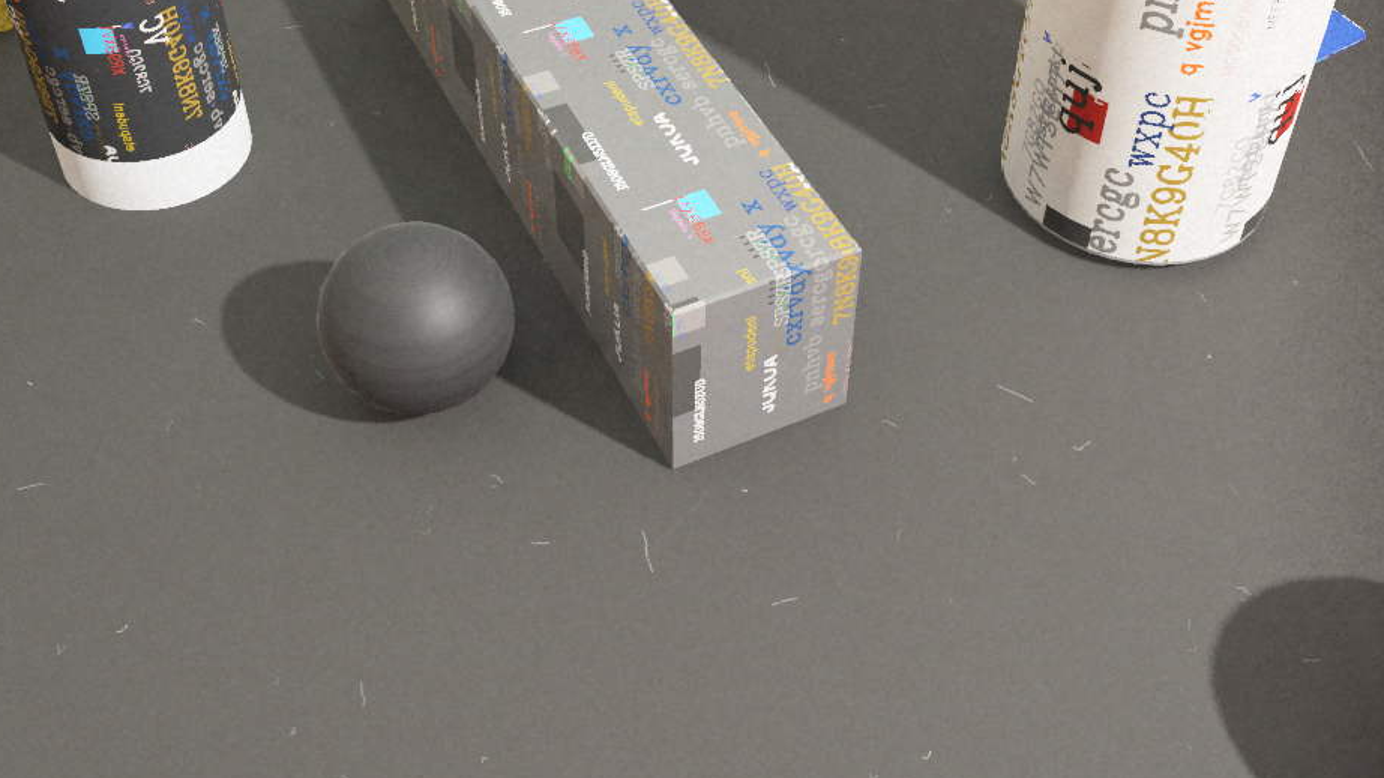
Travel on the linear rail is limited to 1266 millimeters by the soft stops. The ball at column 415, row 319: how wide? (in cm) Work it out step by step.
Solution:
Depth ≈ 35.3 cm
Opposite edges: (317, 318), (514, 318)
Size in pixels = 514 − 317 = 197 px
Focal length ≈ 1760 px
Real size = depth × size in pixels / focal length = 35.3 × 197 / 1760 = 4.0 cm
